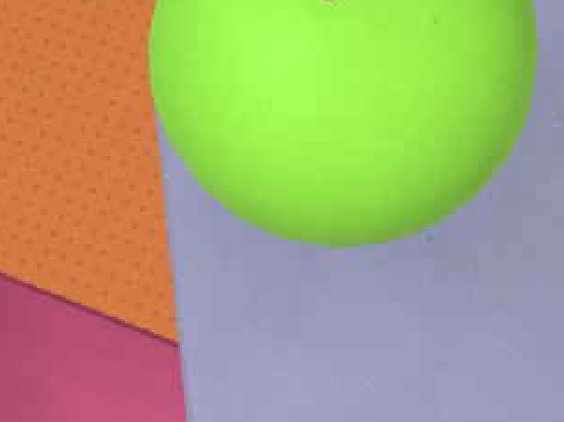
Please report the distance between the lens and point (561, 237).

29 cm.

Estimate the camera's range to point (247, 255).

29.5 cm.

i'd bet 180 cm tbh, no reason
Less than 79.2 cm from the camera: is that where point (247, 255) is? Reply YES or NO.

YES.

